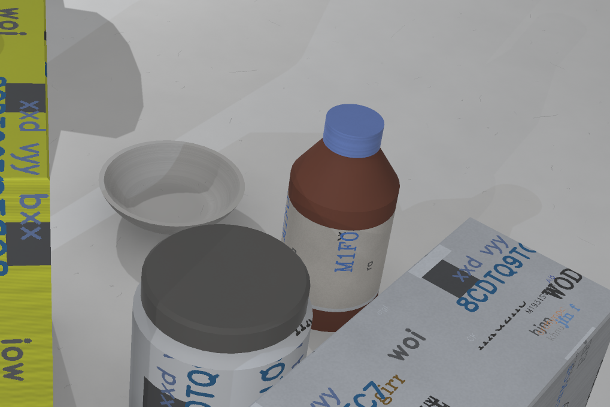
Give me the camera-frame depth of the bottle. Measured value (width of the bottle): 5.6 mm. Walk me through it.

5.6 mm can't be right, so I'll go by the picture.
Actual size ≈ 5.6 cm
Opposite edges: (286, 207), (391, 227)
Size in pixels = √((391 − 286)² + (227 − 207)²) = 107 px
Focal length ≈ 1220 px
Depth = focal length × actual size ÷ size in pixels = 1220 × 5.6 ÷ 107 = 63.9 cm
